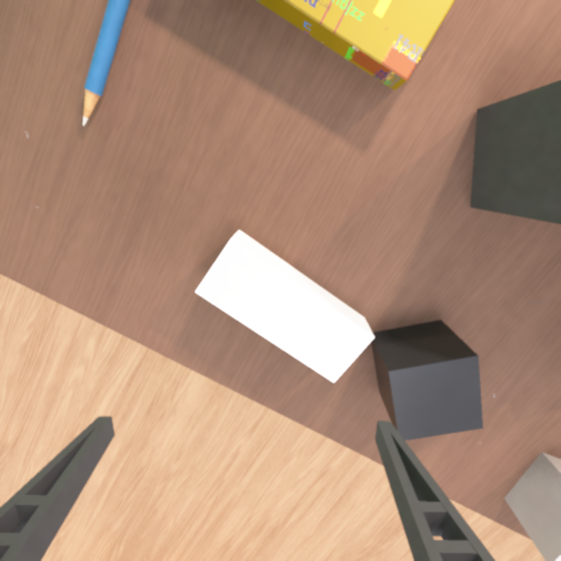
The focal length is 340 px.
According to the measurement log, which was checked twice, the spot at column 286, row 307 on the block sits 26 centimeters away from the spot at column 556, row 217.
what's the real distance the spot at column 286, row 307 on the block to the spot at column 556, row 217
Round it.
26 centimeters
